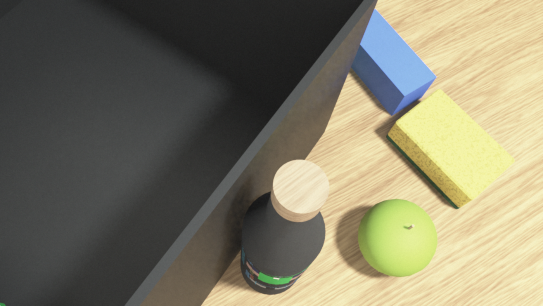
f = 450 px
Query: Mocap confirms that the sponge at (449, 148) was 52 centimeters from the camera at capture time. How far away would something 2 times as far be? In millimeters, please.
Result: 1040 mm
